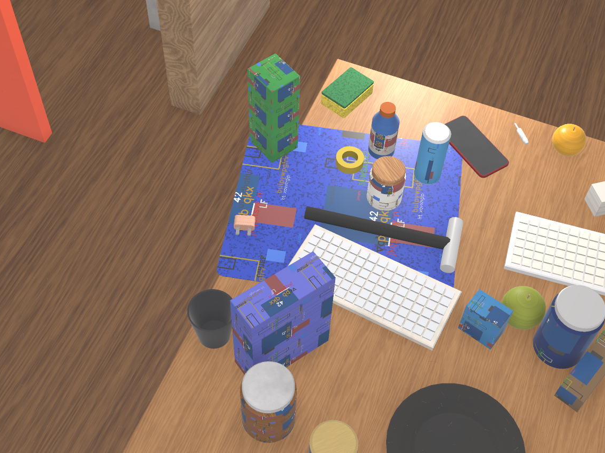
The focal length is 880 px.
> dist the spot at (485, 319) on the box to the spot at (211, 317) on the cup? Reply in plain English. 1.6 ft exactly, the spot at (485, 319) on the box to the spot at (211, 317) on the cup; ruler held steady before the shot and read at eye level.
From what you told me, 1.6 ft.
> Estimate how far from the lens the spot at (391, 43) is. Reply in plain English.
Depth: 10.8 ft.
